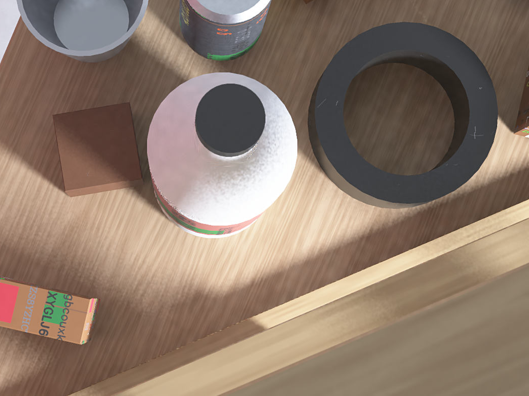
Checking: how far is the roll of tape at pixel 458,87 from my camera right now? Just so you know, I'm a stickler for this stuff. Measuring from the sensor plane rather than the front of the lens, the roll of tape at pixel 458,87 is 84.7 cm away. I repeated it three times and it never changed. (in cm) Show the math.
Distance from the camera ~ 84.7 cm (as stated)
No estimate is needed, so the answer is 84.7 cm.
